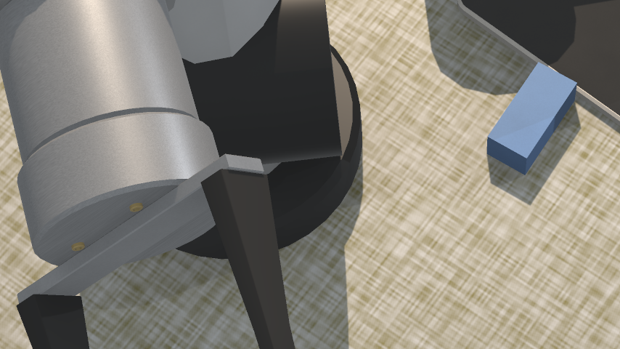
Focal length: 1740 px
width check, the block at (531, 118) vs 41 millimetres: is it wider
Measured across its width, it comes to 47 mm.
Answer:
Yes
